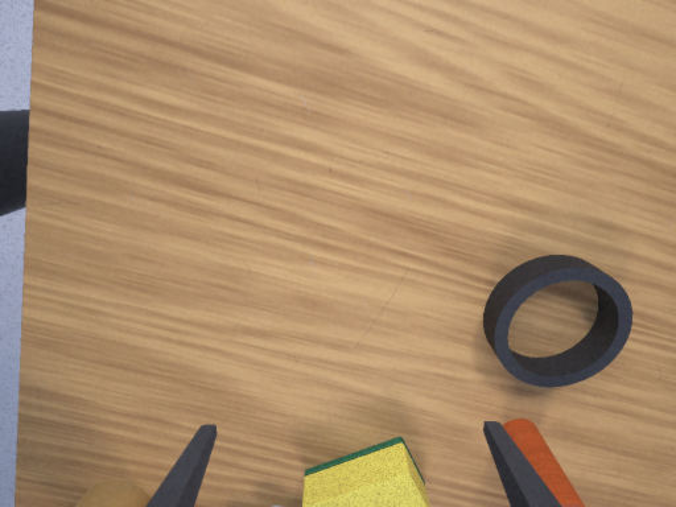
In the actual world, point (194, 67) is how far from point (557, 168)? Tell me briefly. Point (194, 67) and point (557, 168) are 0.238 m apart.
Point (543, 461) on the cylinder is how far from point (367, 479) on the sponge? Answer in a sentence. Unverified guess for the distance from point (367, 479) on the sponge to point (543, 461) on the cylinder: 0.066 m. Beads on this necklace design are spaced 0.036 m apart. The segment joining point (367, 479) on the sponge and point (543, 461) on the cylinder has a length of 0.13 m.
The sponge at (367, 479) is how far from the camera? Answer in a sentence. The z-distance from the camera to the sponge at (367, 479) is 0.329 m.
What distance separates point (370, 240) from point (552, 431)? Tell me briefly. Going straight from point (370, 240) to point (552, 431) covers 0.23 m.
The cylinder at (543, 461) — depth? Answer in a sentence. The distance from the camera to the cylinder at (543, 461) is 0.309 m.
